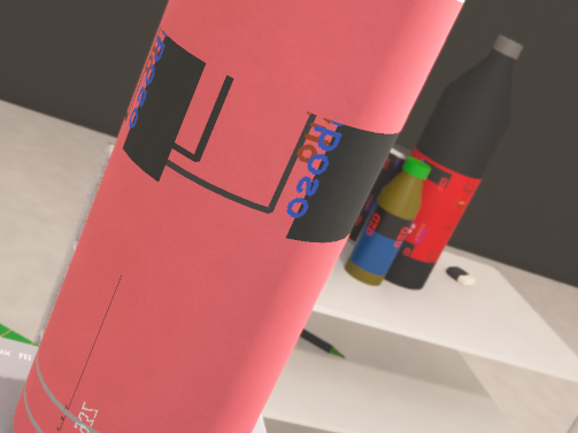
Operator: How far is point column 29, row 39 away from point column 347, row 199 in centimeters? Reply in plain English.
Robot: roughly 316.6 centimeters
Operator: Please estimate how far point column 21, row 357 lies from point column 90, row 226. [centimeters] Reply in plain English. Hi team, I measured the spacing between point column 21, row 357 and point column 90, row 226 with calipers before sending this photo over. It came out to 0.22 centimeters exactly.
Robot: 0.22 centimeters can't be right. It looks like about 6.9 centimeters.
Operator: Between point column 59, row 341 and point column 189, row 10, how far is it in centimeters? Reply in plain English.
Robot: Somewhere around 7.4 centimeters.
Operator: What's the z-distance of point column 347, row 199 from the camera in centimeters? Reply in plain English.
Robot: Roughly 16.8 centimeters.
